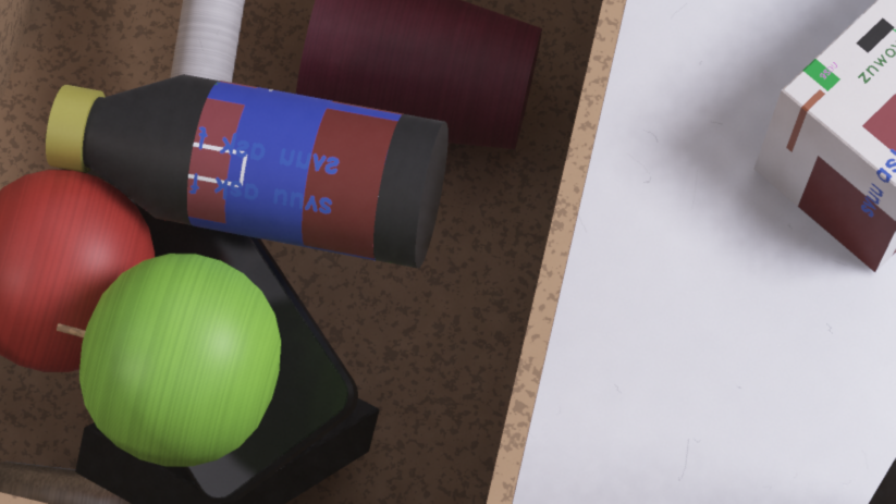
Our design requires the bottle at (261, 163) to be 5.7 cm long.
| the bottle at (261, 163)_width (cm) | 5.2 |
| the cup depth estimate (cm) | 108.3 |
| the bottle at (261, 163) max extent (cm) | 14.1 |
